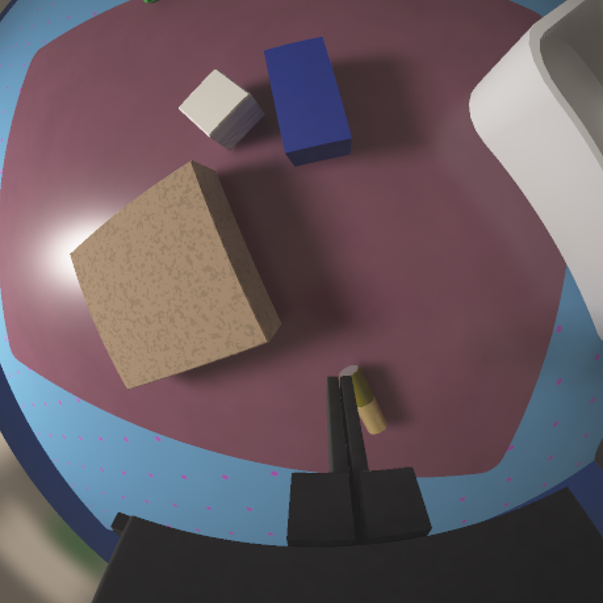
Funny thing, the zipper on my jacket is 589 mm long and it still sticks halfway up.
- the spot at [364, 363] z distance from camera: 179 mm.
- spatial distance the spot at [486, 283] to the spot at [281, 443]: 185 mm.
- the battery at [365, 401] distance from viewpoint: 170 mm.
